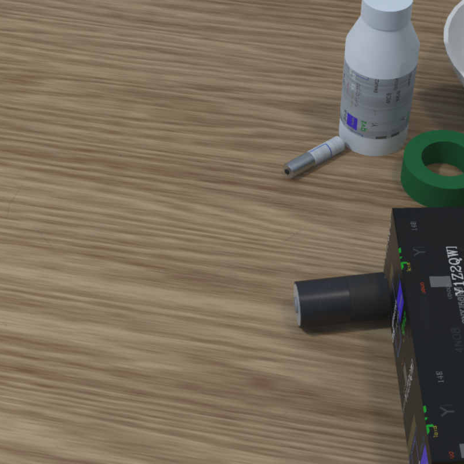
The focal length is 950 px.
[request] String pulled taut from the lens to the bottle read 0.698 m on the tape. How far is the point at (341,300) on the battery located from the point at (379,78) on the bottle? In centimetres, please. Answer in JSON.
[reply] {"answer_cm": 17.8}
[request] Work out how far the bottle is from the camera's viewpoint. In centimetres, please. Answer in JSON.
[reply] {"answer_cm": 69.8}
